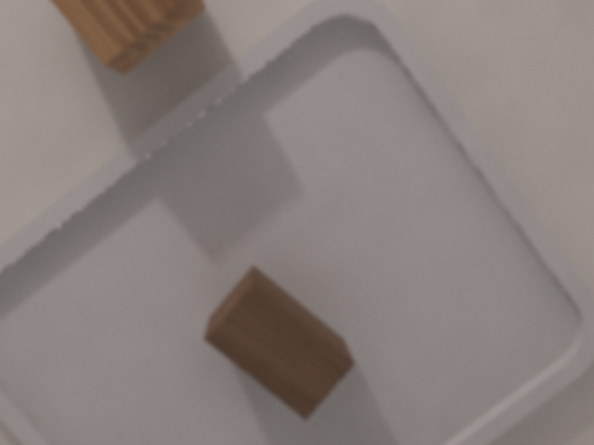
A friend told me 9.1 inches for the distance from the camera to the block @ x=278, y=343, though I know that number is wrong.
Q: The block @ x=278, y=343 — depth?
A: 10.7 inches
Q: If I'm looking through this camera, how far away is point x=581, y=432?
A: 12.7 inches
